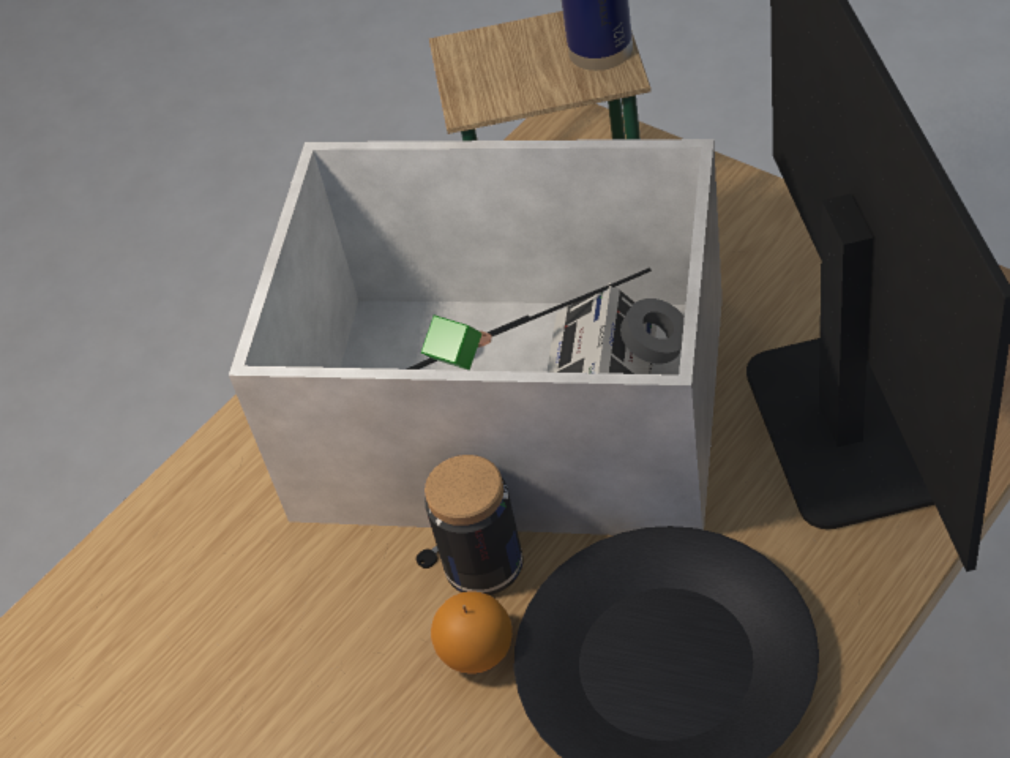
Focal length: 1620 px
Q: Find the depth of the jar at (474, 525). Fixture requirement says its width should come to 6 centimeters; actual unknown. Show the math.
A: Real size ~ 7.2 cm
Edges: (434, 535), (513, 515)
Apparent size = sqrt((513 - 434)**2 + (535 - 515)**2) = 81 px
Distance = focal length * real size / apparent size = 1620 * 7.2 / 81 = 144.0 cm
